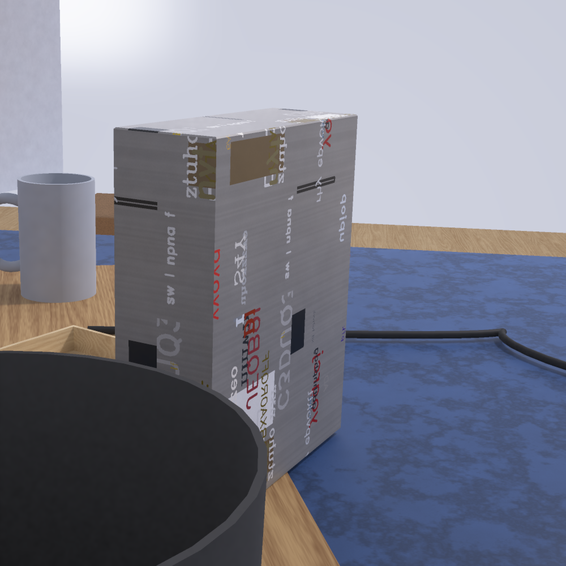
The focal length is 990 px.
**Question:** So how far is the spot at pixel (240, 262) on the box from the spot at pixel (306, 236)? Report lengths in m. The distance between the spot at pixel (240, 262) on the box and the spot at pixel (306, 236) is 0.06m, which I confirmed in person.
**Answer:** 0.06m

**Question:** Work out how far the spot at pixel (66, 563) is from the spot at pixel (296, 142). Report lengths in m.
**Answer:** 0.19m

